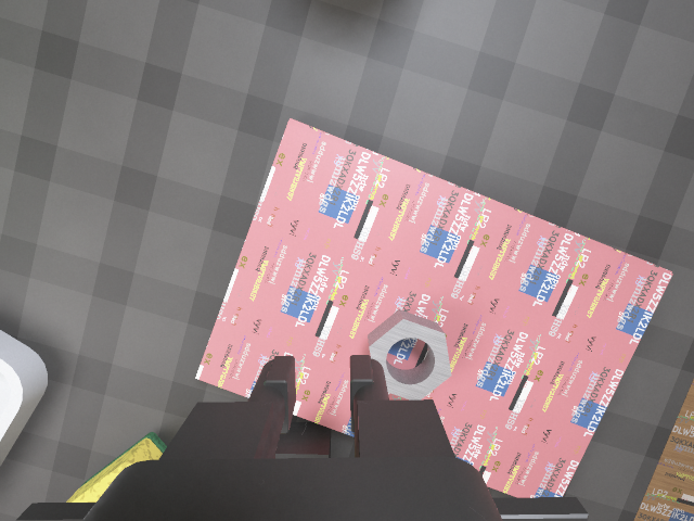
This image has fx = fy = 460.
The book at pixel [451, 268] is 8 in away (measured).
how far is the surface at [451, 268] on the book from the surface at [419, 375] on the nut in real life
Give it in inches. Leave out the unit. 2
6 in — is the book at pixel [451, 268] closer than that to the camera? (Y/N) N
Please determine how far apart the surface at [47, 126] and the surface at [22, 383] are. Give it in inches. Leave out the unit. 5
